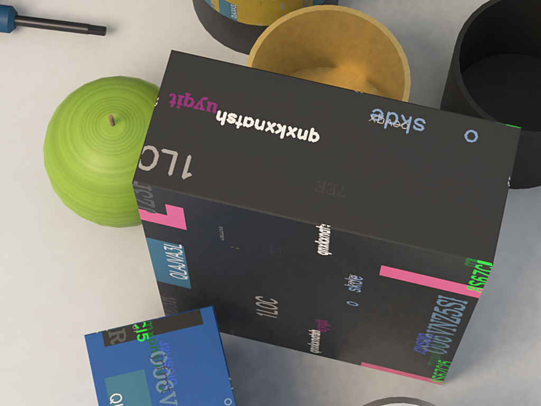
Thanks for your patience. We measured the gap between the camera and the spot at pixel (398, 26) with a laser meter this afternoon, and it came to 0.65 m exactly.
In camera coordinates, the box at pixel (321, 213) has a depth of 0.46 m.
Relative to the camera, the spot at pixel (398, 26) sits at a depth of 0.65 m.
